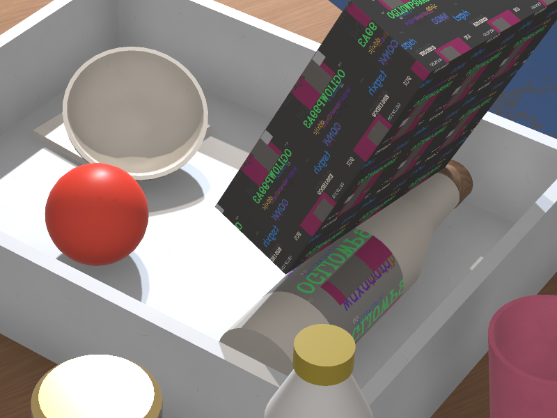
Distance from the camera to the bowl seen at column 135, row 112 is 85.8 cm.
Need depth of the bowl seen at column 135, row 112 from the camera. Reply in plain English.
85.8 cm, as you mentioned.
